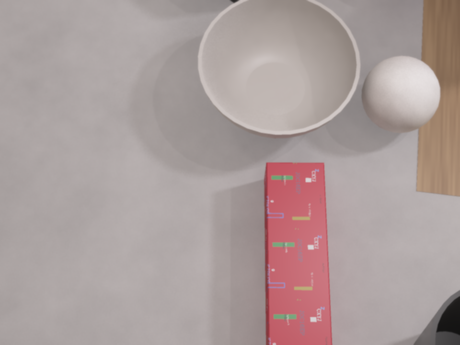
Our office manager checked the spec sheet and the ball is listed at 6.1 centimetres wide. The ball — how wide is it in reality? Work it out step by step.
True size = 6.1 cm (from the question)
Answer: 6.1 cm
